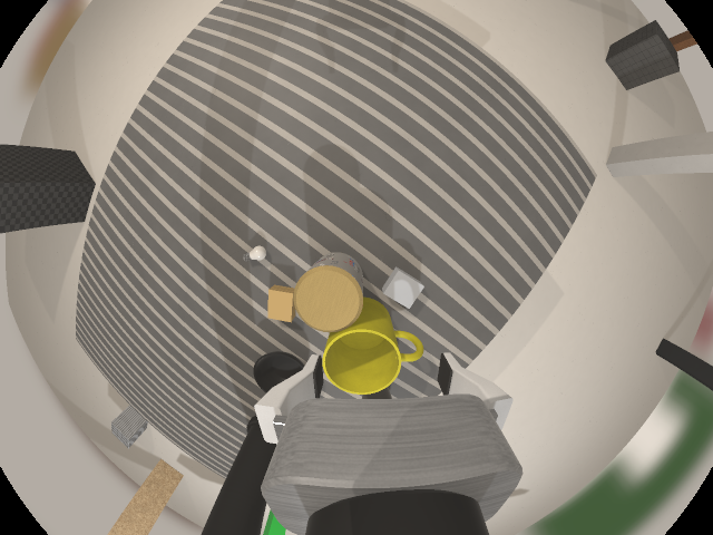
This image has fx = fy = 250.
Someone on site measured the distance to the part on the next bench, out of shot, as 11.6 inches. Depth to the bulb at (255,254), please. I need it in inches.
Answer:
13.4 inches.
